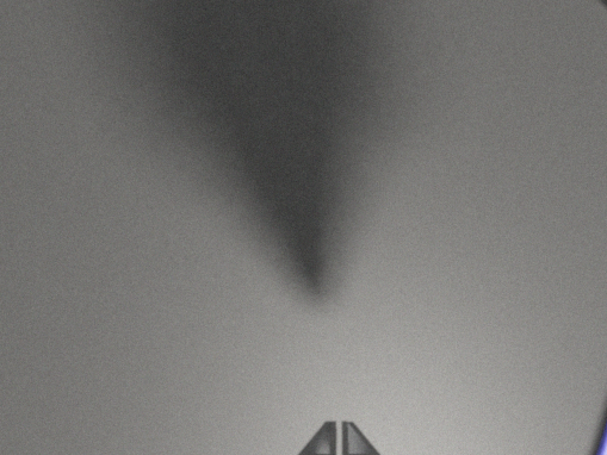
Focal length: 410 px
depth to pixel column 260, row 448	0.161 m
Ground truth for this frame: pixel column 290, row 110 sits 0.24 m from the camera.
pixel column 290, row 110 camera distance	0.24 m
